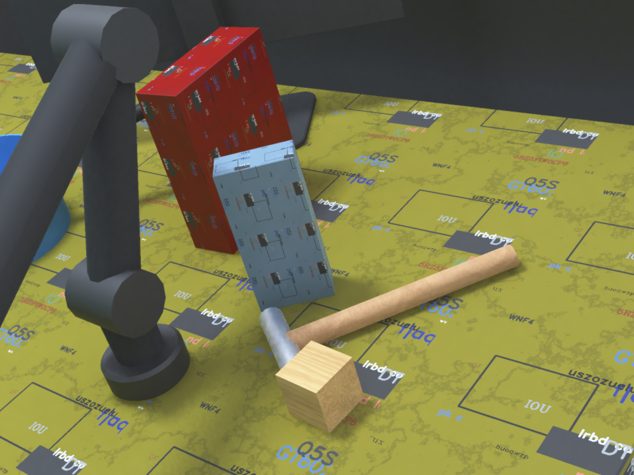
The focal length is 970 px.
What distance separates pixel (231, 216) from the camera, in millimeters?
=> roughly 1026 mm
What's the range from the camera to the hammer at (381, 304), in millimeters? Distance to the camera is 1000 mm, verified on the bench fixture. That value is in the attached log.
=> 1000 mm
